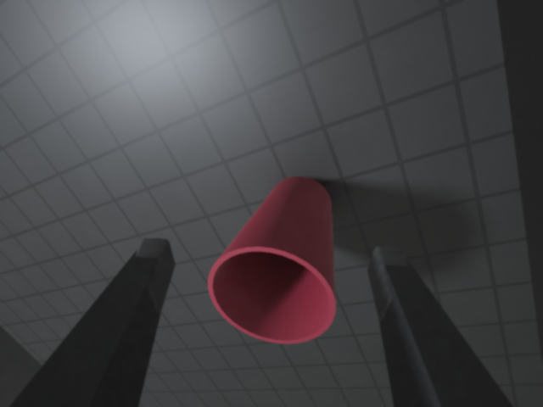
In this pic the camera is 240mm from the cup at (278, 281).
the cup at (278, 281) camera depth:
240mm.
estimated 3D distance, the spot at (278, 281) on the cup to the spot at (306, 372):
215mm.
